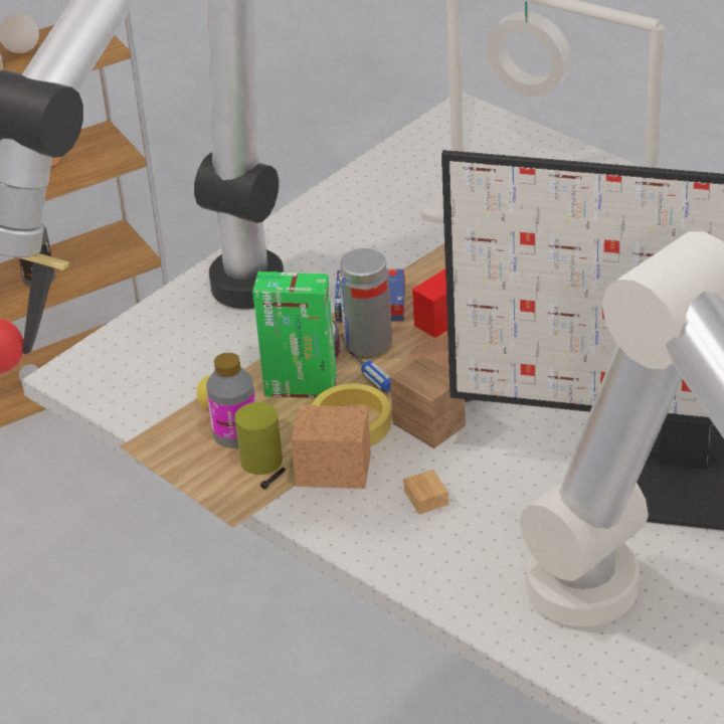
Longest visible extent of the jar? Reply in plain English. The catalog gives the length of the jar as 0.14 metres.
It's 0.14 metres long.
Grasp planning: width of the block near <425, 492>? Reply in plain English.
0.04 metres wide.
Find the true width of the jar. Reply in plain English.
0.06 metres wide.
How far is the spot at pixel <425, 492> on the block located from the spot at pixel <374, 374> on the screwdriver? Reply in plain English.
Straight line: 0.23 metres.
